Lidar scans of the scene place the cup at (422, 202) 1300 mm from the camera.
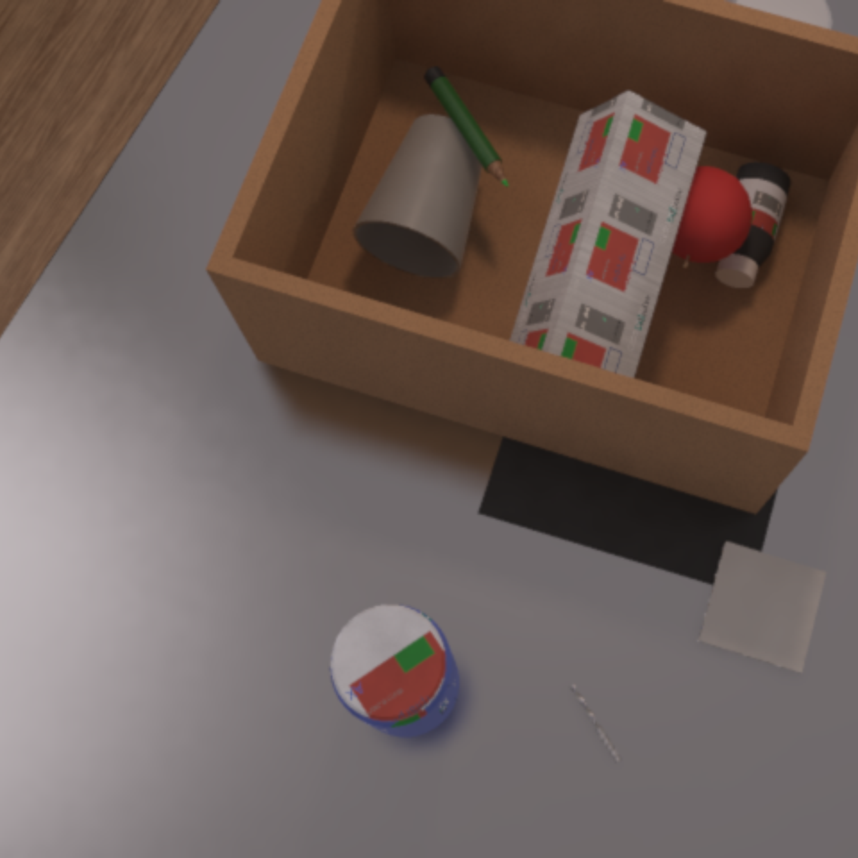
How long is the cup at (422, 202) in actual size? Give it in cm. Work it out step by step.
Distance from the camera = 130.0 cm (as stated)
Endpoints: (396, 267), (466, 143)
Apparent size = sqrt((466 - 396)^2 + (267 - 143)^2) = 142 px
Focal length ≈ 1220 px
Actual size = distance from the camera * apparent size / focal length = 130.0 * 142 / 1220 = 15.1 cm
